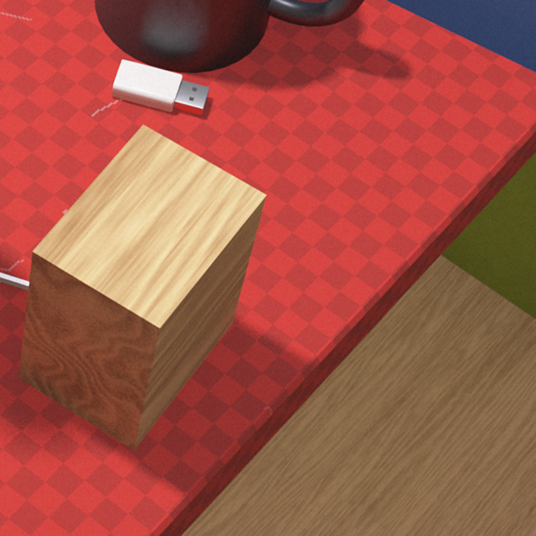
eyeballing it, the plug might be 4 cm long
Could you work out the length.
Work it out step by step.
Distance from the camera ≈ 82.5 cm
Edges: (116, 77), (205, 101)
Size in the image = √((205 - 116)² + (101 - 77)²) = 92 px
Focal length ≈ 2050 px
True size = distance from the camera · size in the image / focal length = 82.5 · 92 / 2050 = 3.7 cm
